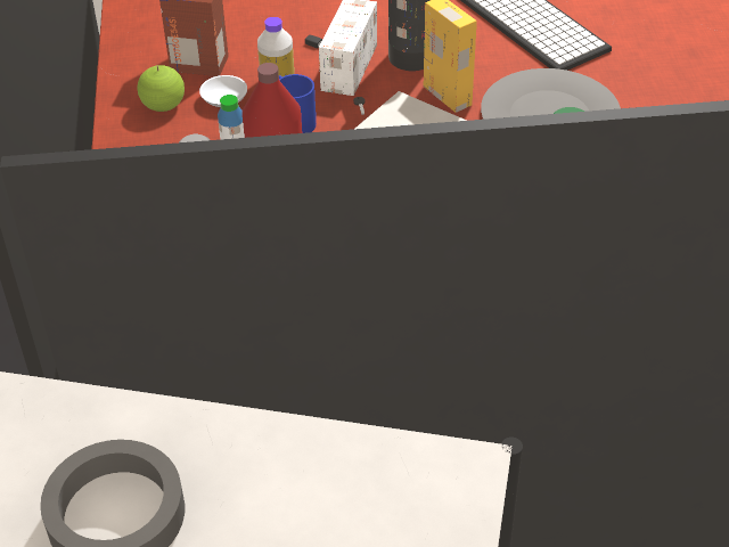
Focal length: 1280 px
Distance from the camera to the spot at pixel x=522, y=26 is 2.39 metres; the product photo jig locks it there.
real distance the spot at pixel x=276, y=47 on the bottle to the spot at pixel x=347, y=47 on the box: 0.12 metres
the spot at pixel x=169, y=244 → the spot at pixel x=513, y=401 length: 0.59 metres
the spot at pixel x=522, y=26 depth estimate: 2.39 metres
